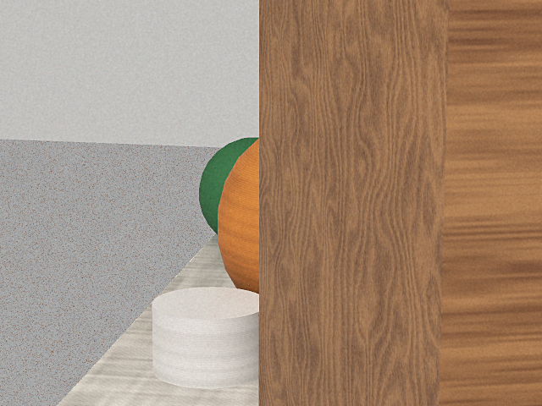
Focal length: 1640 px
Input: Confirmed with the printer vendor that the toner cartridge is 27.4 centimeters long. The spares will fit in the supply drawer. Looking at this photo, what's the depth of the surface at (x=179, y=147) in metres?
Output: 5.122
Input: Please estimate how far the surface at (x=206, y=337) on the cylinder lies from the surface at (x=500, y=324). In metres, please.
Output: 0.244
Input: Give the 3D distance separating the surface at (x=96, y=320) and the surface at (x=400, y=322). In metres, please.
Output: 3.106
